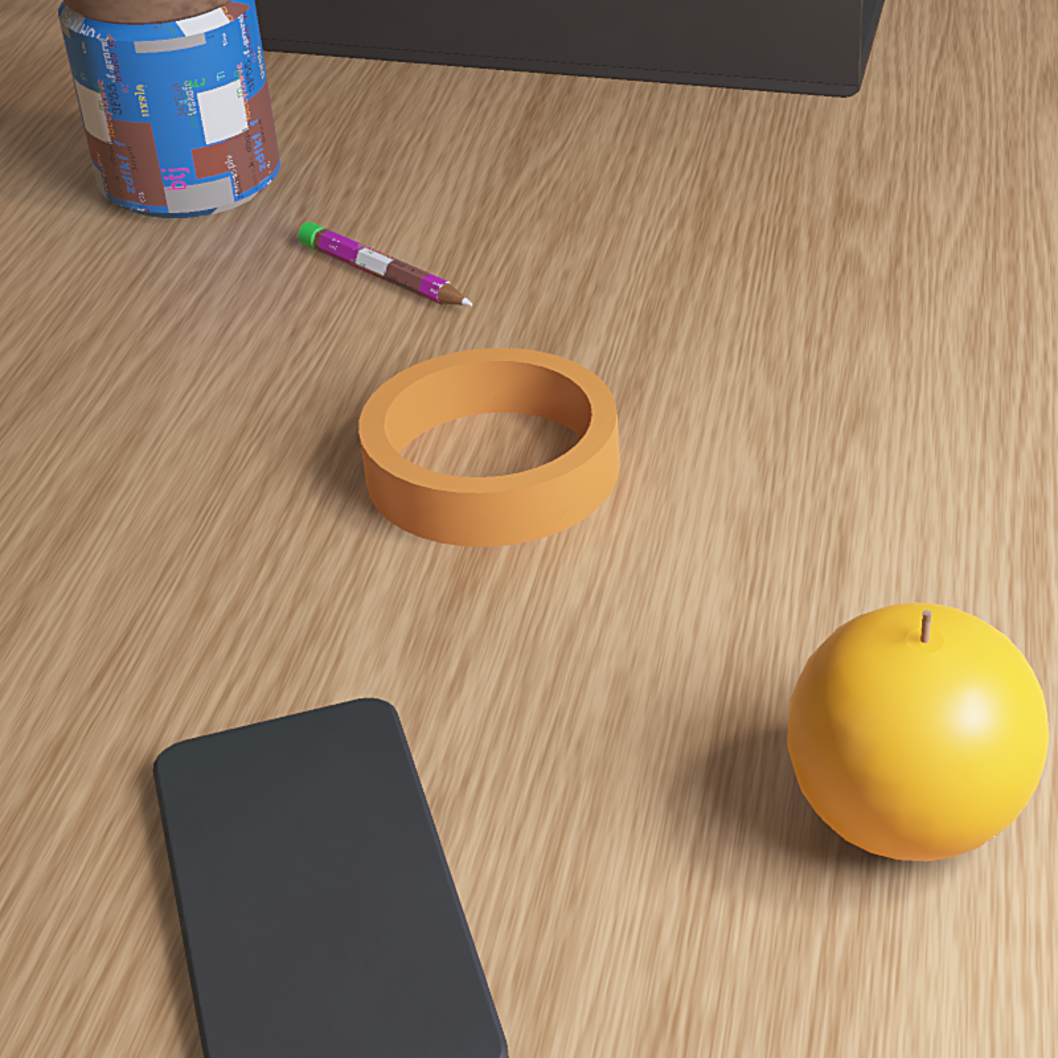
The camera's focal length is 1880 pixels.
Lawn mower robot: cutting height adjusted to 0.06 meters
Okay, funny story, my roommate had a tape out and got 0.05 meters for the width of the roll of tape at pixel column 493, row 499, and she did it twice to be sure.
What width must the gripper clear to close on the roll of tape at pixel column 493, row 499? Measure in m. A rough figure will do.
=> 0.05 meters
